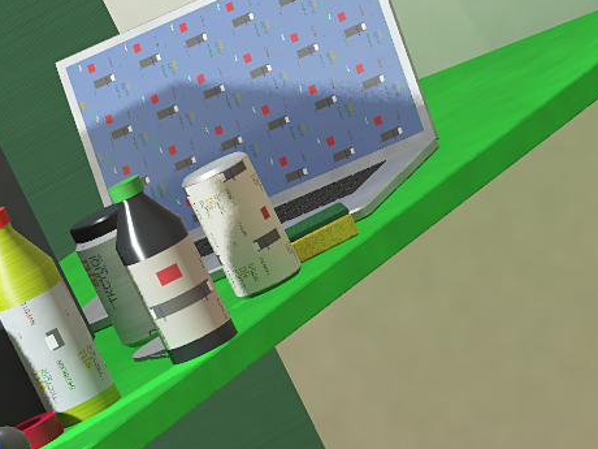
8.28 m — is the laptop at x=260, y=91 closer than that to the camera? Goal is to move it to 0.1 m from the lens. yes
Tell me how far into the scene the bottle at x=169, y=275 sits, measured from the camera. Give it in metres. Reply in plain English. Depth: 5.52 m.
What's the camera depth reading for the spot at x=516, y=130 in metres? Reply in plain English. It's about 5.97 m away.
